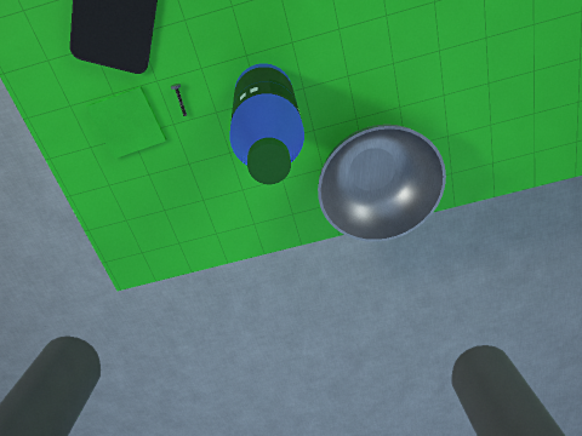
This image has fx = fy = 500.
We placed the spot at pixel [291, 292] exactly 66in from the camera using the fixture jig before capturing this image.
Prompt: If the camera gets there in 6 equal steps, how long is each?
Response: That comes to 11in.

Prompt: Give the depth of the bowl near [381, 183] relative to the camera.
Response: 25in.

